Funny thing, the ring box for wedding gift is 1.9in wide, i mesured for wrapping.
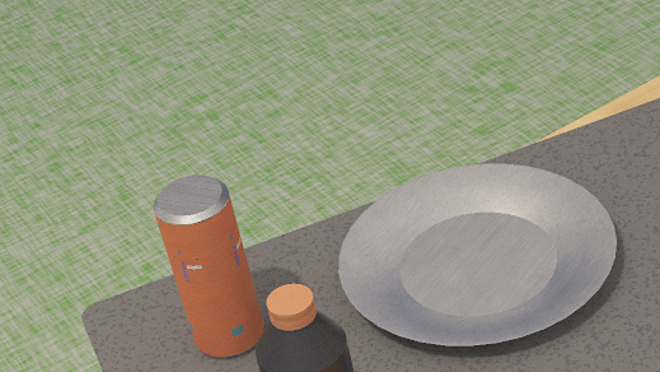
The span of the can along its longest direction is 5in.
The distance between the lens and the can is 43in.
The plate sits 47in from the camera.
